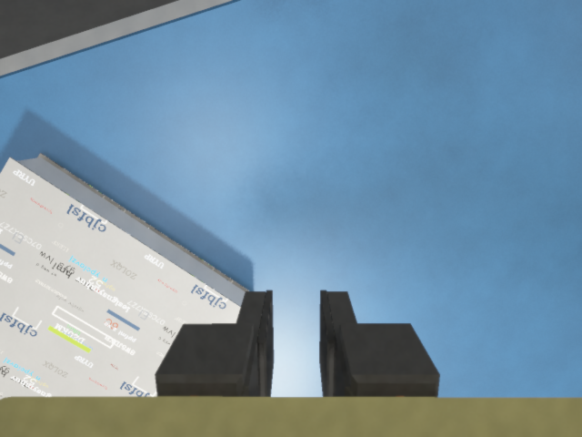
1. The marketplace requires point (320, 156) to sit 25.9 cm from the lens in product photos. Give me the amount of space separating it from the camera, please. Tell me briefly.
Around 23.1 cm.
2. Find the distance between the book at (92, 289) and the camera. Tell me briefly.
Roughly 21.9 cm from the viewpoint.
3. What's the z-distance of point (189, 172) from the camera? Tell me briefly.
Maybe 23.1 cm.
